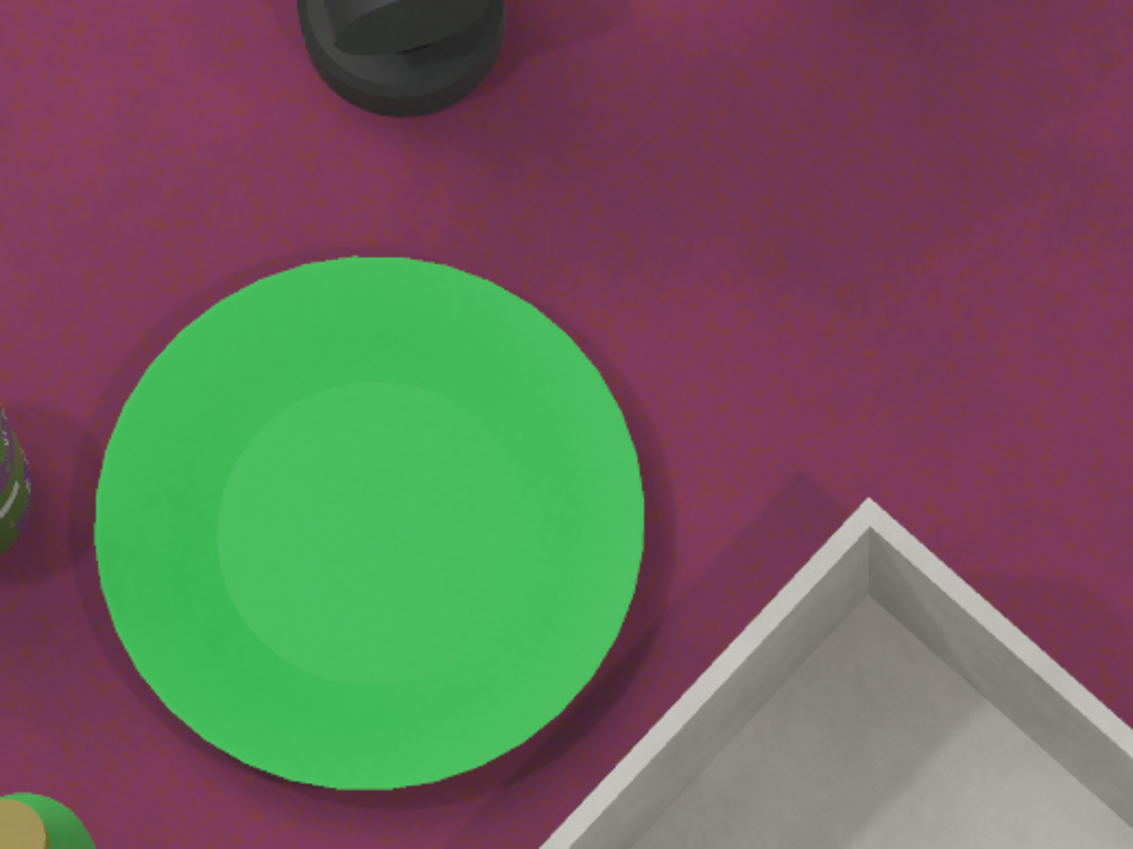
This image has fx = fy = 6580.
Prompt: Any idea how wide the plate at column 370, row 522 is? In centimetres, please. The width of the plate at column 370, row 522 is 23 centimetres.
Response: 23 centimetres

